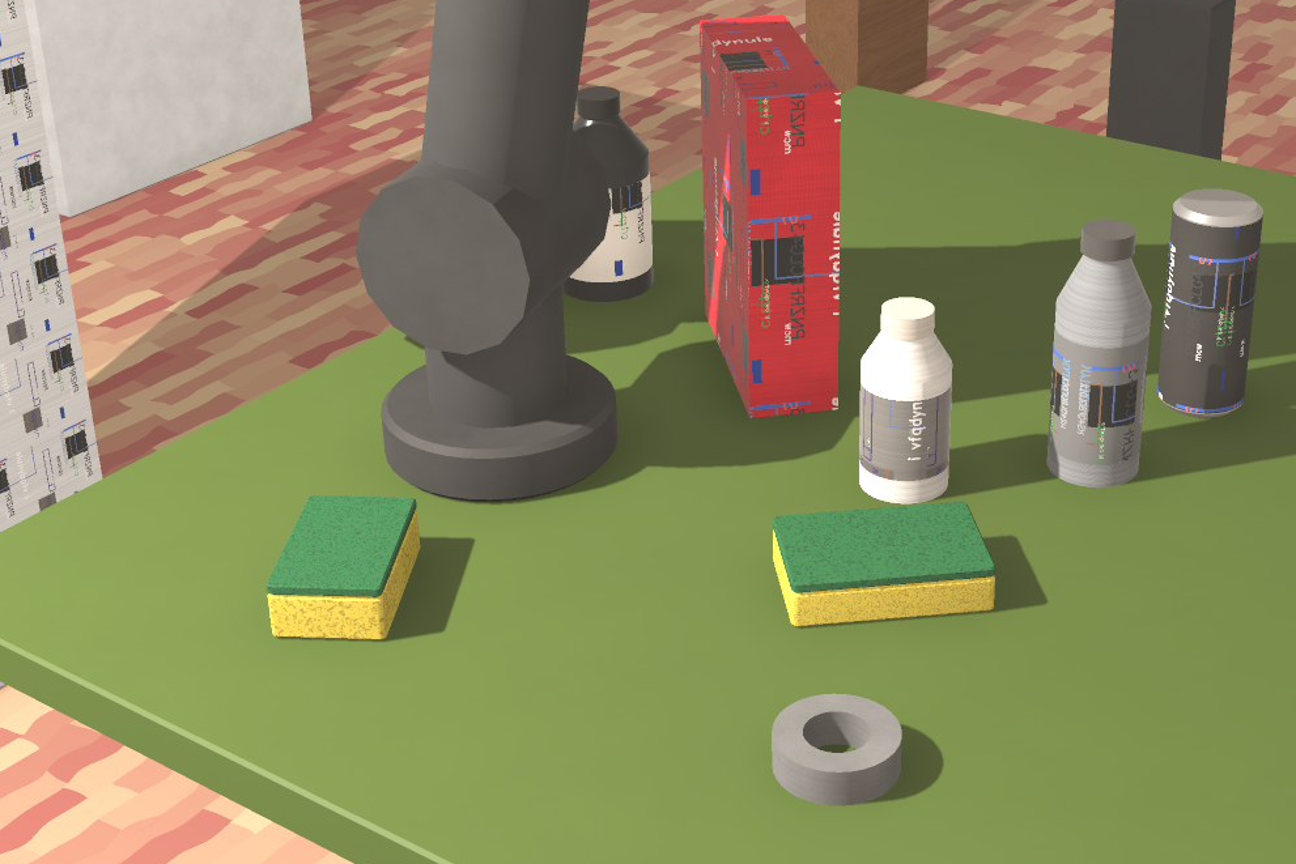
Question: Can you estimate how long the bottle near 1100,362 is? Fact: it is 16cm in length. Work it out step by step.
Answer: True size = 16.0 cm (from the question)
No estimate is needed, so the answer is 16.0 cm.
